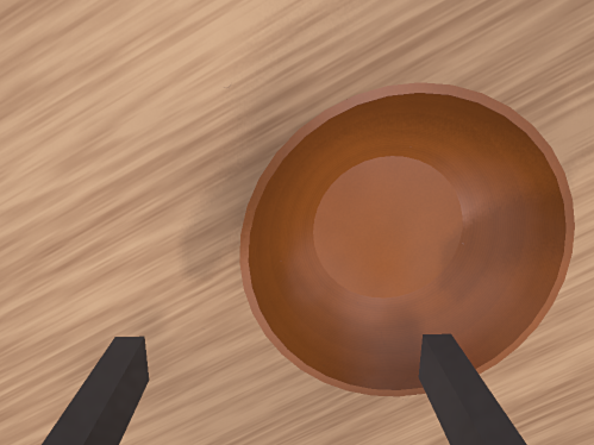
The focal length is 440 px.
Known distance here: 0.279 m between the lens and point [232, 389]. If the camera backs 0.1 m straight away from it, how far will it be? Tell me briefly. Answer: Going by the figure you gave, it's 0.379 m.
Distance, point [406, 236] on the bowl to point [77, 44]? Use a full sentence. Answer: Between point [406, 236] on the bowl and point [77, 44], the distance is 0.195 m.
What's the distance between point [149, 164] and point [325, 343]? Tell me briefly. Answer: The distance from point [149, 164] to point [325, 343] is 0.134 m.
